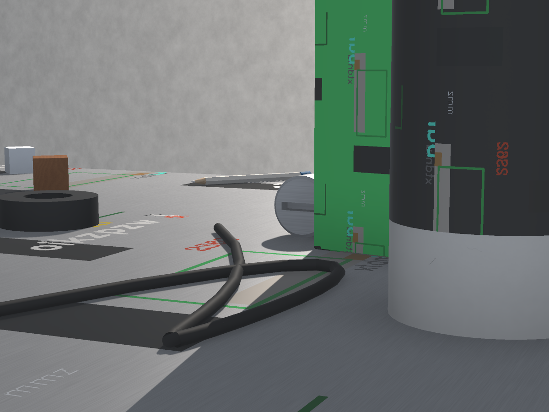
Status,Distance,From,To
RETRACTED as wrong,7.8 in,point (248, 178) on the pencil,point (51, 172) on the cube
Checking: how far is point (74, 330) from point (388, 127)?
About 8.9 in

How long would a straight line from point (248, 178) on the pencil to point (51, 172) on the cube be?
About 7 in

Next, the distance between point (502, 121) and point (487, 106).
About 0.3 in

